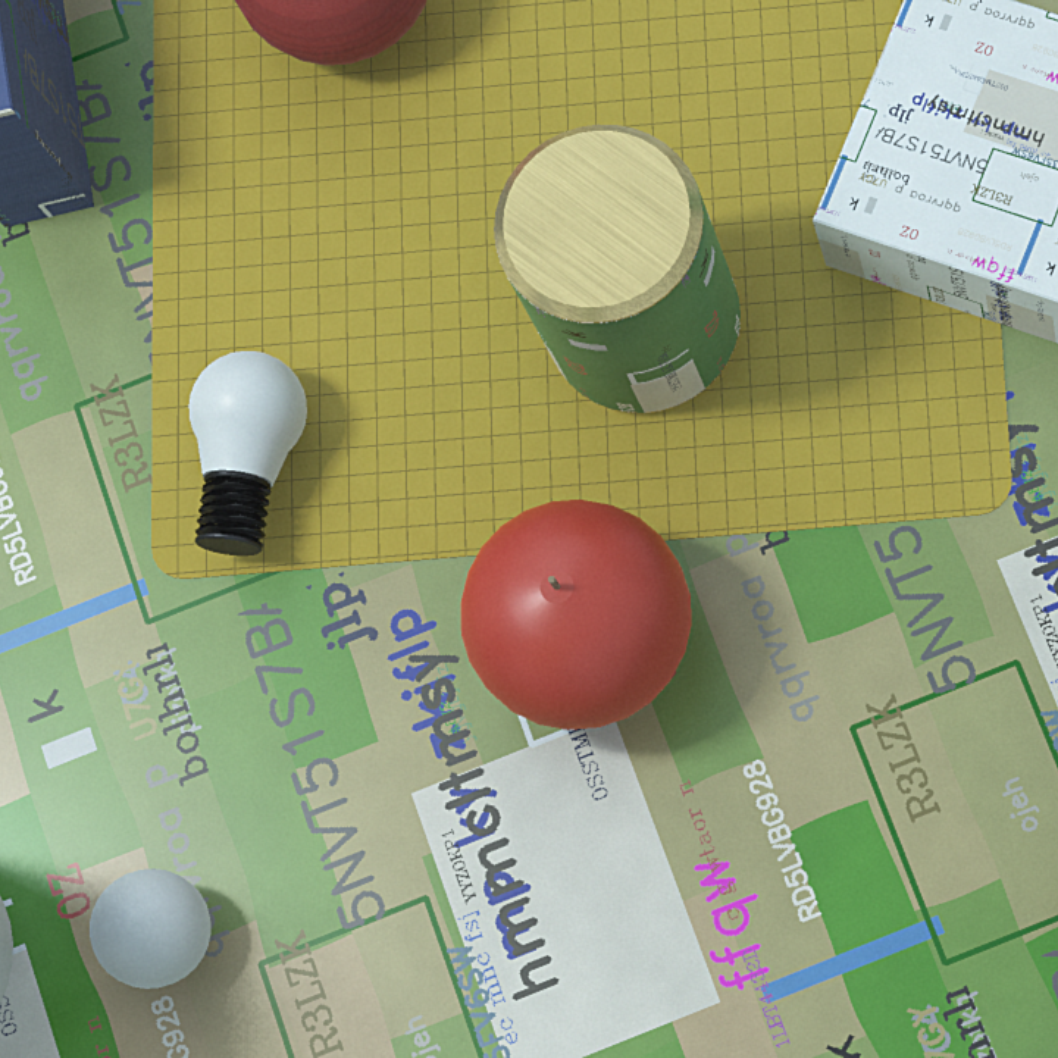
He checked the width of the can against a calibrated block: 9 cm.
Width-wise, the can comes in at 9 cm.
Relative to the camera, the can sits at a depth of 150 cm.
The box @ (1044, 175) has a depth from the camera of 158 cm.
